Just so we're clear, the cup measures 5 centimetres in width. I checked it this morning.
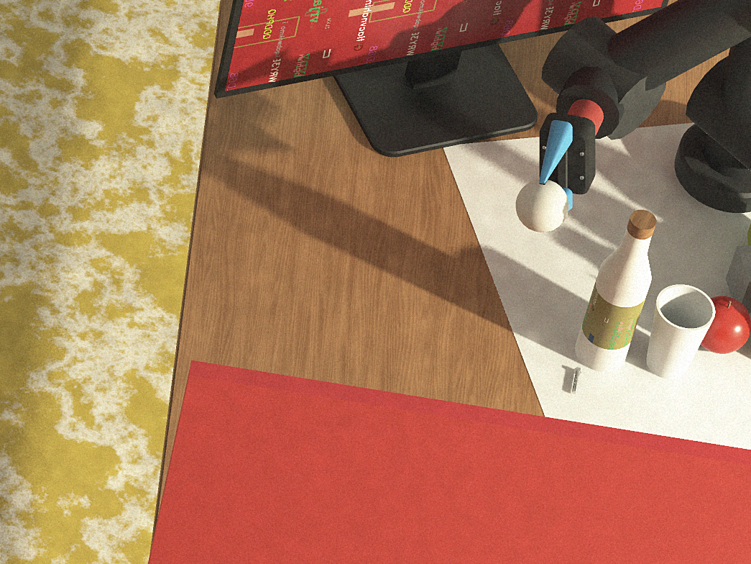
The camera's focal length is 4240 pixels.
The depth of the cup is 398 centimetres.
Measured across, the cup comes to 5 centimetres.
